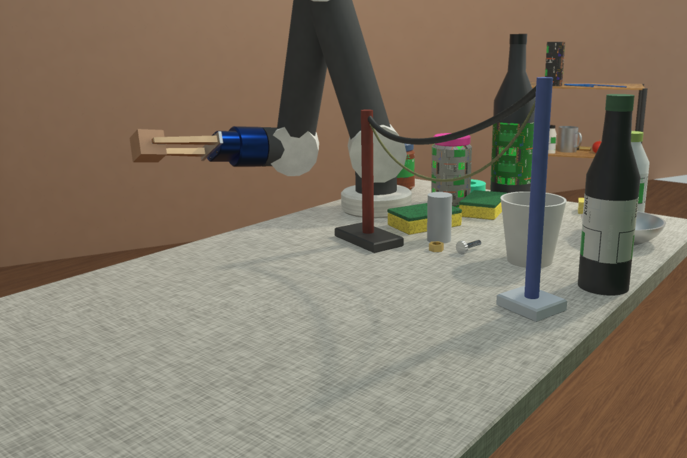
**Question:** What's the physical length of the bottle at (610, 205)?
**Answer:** My estimate is 23.3 centimetres.

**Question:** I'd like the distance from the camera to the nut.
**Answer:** 92.6 centimetres.

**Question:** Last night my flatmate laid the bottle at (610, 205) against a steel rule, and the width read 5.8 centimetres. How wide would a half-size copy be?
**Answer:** Going by the figure you gave, it's 2.9 centimetres.

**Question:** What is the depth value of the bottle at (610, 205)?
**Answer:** Depth: 74 centimetres.

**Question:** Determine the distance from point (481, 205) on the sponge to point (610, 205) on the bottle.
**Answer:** I get 36.2 centimetres.

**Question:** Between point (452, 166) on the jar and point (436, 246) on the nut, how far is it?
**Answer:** 26.2 centimetres

